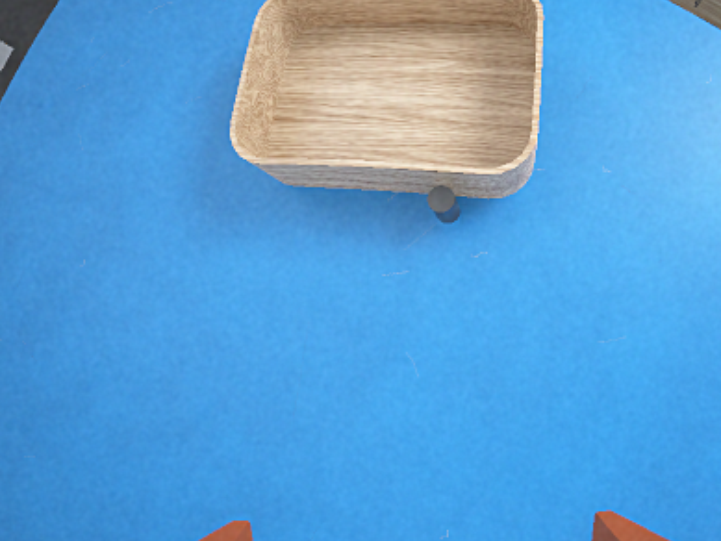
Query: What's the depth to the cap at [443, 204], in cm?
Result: 28
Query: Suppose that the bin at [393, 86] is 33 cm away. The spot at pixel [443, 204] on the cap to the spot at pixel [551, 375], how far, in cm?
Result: 11.5
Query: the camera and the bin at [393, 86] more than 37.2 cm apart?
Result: no
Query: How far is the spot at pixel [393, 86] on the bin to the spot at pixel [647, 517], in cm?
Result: 31.3
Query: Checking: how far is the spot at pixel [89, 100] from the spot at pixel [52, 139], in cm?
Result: 5.2
